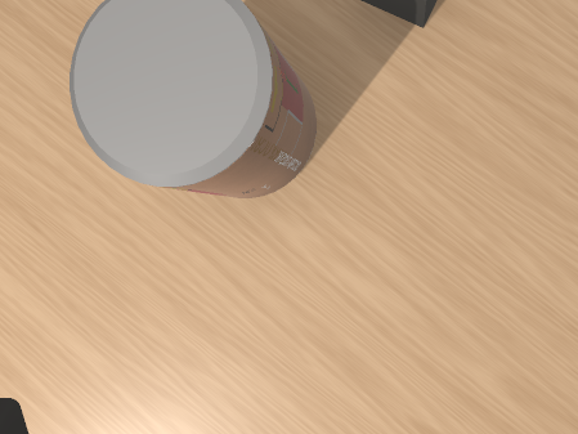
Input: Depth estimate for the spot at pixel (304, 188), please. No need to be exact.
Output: Around 31 centimetres.
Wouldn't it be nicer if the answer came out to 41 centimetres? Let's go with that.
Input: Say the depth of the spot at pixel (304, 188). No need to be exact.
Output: Around 31 centimetres.
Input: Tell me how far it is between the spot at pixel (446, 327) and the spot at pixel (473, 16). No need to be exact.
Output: Around 15 centimetres.
